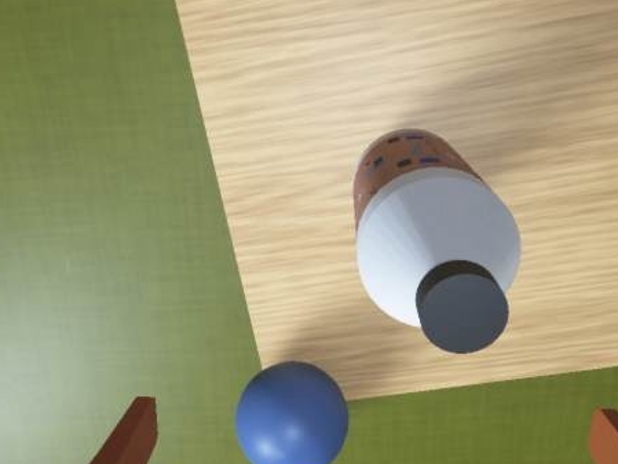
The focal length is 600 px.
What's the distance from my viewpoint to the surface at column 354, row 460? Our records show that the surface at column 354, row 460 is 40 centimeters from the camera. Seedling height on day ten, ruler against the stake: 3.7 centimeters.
40 centimeters.
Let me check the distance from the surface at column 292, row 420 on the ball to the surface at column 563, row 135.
Approximately 21.4 centimeters.
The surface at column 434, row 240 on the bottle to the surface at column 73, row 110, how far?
Approximately 23 centimeters.
